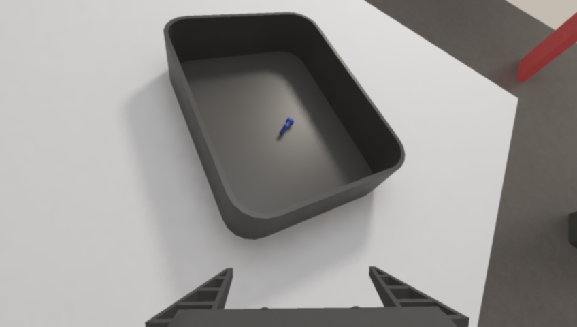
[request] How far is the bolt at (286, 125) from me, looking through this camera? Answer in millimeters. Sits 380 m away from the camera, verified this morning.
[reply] It looks closer to 385 mm, so I'd double-check that 380 m.
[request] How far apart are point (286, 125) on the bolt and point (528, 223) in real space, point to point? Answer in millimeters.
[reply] Around 1995 mm, point to point.
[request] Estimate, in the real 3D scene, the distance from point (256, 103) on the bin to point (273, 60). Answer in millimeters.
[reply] About 101 mm.
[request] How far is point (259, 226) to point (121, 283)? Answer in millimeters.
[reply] Roughly 136 mm in a straight line.
